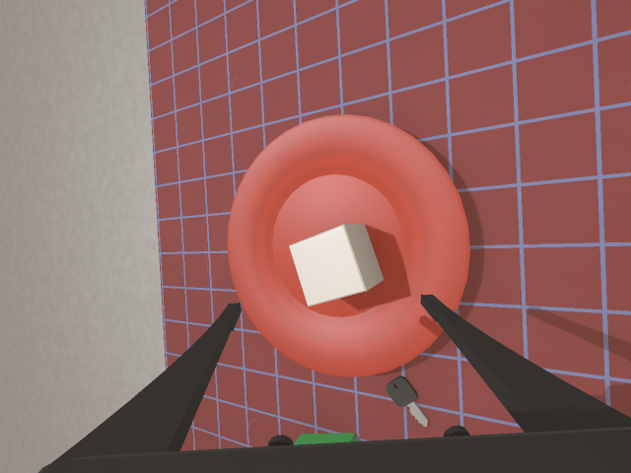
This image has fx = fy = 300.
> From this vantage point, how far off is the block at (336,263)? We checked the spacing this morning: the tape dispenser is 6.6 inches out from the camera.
Around 8.8 inches.
